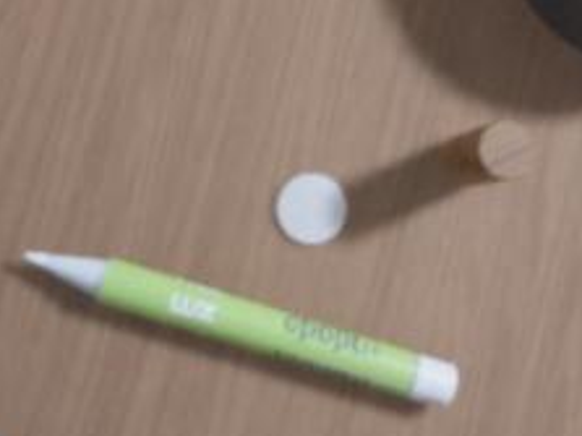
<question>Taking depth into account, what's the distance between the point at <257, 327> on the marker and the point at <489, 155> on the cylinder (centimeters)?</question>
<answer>8.9 centimeters</answer>
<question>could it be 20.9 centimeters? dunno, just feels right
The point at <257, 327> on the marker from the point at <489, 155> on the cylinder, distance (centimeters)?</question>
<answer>8.9 centimeters</answer>
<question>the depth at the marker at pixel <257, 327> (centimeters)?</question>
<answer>33.1 centimeters</answer>
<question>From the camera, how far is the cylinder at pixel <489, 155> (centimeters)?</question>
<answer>31 centimeters</answer>
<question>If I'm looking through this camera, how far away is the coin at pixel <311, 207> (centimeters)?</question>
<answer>34.5 centimeters</answer>
